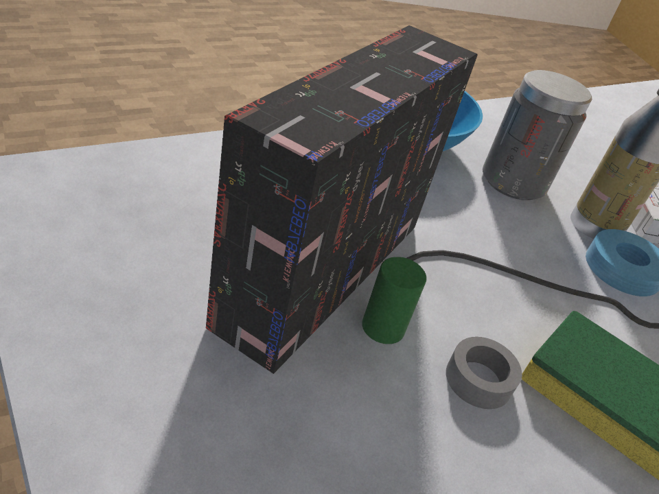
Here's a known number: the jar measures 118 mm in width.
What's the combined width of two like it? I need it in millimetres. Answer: That would be 236 mm.
